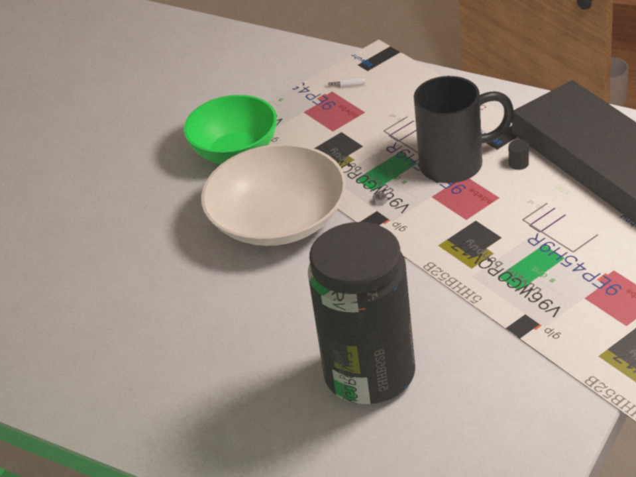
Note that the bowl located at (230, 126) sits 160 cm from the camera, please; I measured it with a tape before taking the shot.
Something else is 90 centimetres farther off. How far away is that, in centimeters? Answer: 250 centimetres
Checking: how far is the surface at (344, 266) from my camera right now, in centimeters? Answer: 119.8 centimetres
